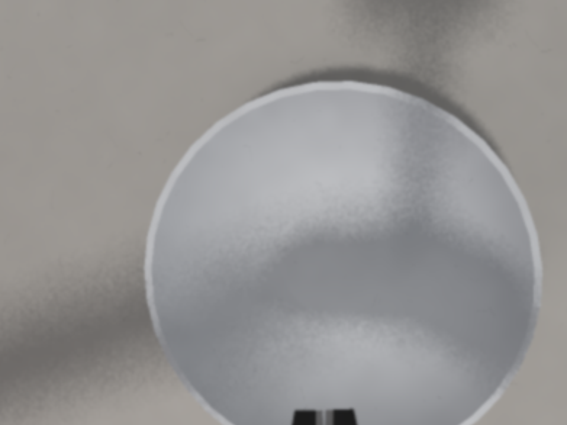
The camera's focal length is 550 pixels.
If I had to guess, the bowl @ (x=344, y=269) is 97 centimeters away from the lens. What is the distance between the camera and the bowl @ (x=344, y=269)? The bowl @ (x=344, y=269) sits about 27.1 centimeters away.
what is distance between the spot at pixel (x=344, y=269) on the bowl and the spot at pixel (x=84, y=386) The distance is about 16 centimeters.
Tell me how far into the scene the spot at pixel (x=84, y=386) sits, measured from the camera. 31.2 centimeters or so.
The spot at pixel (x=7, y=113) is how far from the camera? Somewhere near 29.5 centimeters.
